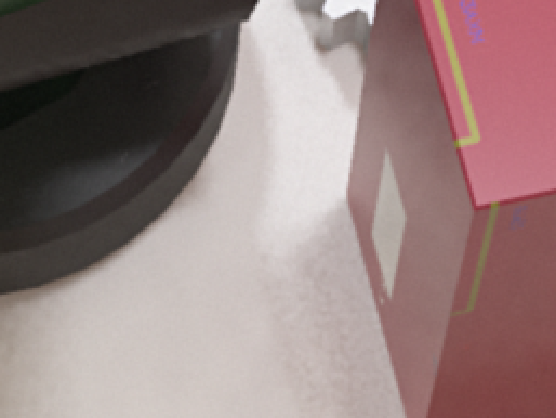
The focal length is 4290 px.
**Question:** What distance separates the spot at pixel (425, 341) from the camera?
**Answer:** 95.8 cm.

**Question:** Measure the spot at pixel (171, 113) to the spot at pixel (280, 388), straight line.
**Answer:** 7.1 cm.

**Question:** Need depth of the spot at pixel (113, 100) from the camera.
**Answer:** 100.1 cm.

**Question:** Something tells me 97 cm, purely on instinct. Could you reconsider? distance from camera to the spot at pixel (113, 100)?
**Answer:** 100.1 cm.

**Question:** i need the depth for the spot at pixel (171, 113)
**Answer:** 100 cm.

